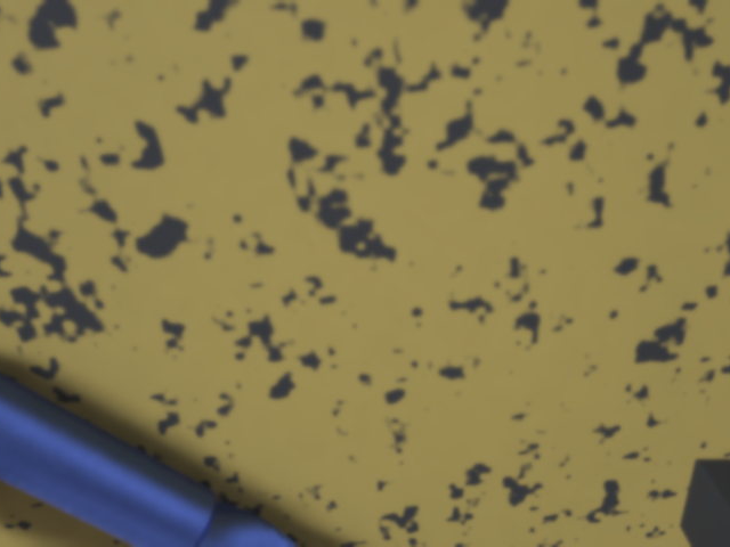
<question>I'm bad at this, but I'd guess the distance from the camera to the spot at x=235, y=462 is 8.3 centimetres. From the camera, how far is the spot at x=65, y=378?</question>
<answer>9.7 centimetres</answer>
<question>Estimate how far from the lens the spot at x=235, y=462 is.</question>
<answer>10.5 centimetres</answer>
